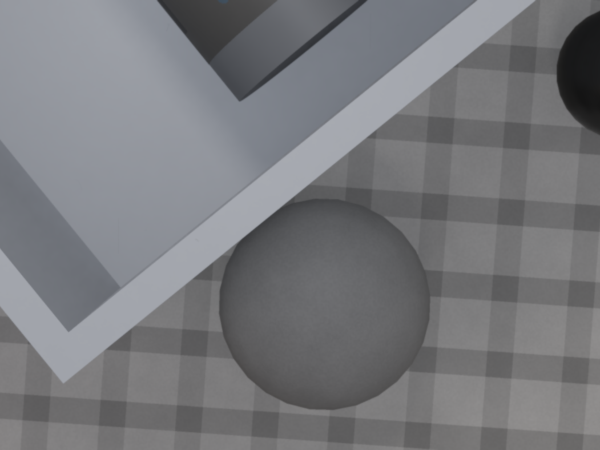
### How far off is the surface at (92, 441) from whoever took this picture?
59.8 cm

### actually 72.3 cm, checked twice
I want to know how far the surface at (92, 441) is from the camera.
72.3 cm

